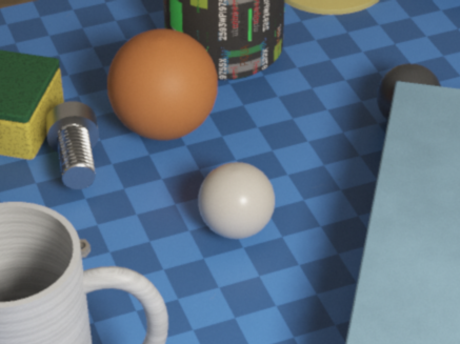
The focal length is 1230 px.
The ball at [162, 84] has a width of 6.5 cm.
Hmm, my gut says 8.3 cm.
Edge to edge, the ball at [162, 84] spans 6.5 cm.
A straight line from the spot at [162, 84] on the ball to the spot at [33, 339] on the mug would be 22.9 cm long.
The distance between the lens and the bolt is 71.9 cm.
